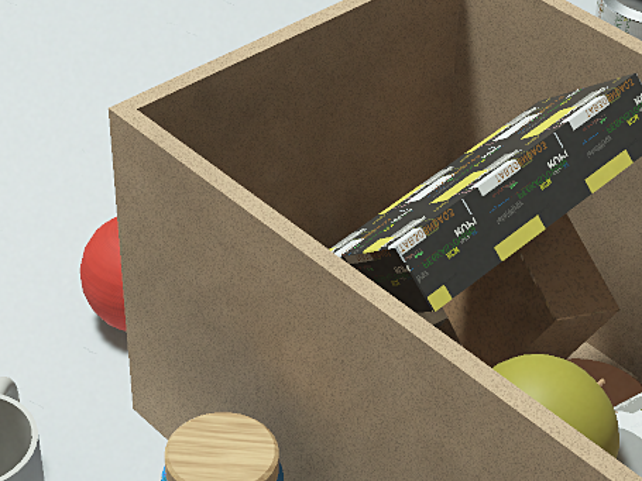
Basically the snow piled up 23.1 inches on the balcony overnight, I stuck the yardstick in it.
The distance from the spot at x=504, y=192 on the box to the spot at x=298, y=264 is 4.5 inches.
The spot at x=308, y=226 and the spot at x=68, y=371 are 6.8 inches apart.
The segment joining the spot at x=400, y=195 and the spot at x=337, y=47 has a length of 5.8 inches.
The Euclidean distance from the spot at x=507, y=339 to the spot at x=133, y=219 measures 8.5 inches.
